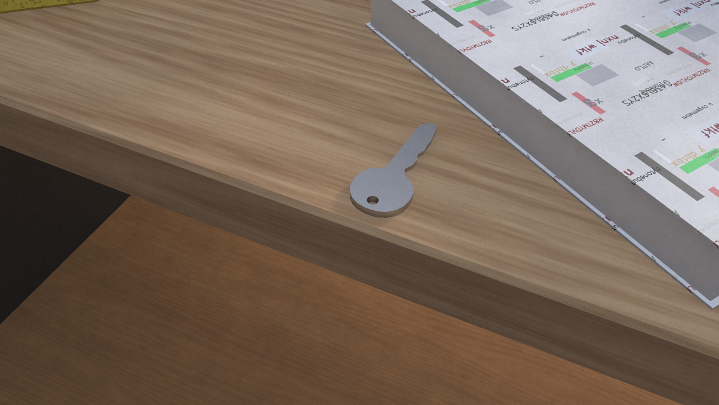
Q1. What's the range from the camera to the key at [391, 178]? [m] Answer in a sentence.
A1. The distance between the lens and the key at [391, 178] is 0.231 m.

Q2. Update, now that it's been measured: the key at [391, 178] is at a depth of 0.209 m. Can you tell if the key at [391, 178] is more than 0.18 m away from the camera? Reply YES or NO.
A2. YES.

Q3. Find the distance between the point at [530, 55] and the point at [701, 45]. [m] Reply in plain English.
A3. Straight-line distance, the point at [530, 55] to the point at [701, 45]: 0.062 m.

